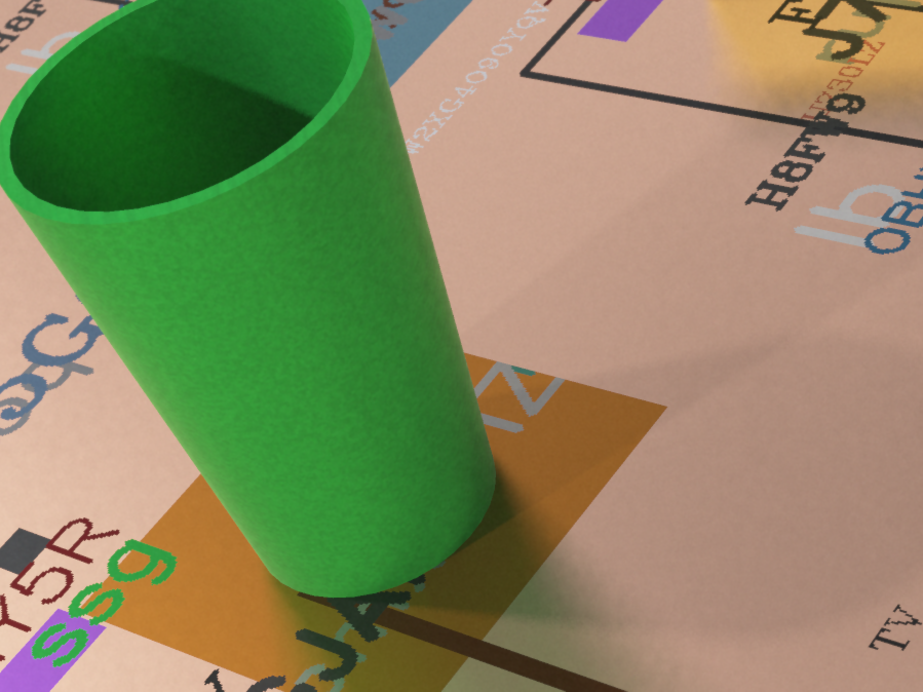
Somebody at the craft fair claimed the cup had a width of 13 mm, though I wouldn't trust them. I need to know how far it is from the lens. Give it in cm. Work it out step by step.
Physical size ~ 5.7 cm
Endpoints: (137, 383), (417, 188)
Size in the image = sqrt((417 - 137)**2 + (383 - 188)**2) = 341 px
Focal length ~ 2810 px
Depth = focal length * physical size / size in the image = 2810 * 5.7 / 341 = 47.0 cm
